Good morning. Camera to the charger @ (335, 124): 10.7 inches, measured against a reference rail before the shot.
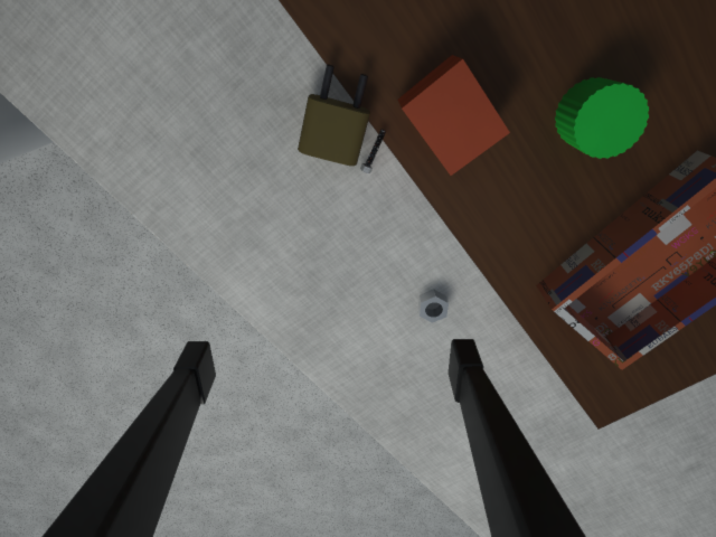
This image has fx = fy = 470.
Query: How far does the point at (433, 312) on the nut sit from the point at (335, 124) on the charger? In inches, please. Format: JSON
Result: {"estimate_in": 6.2}
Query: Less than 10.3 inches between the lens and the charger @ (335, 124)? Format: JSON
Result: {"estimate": false}
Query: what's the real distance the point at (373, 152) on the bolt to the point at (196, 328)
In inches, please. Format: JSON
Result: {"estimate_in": 38.1}
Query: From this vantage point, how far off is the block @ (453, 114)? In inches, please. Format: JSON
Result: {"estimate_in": 10.1}
